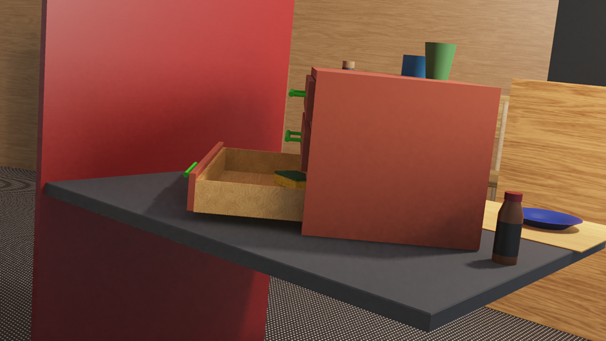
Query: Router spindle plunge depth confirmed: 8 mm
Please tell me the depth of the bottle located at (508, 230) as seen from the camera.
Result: 1176 mm
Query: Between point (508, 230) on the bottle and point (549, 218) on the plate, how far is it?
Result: 448 mm
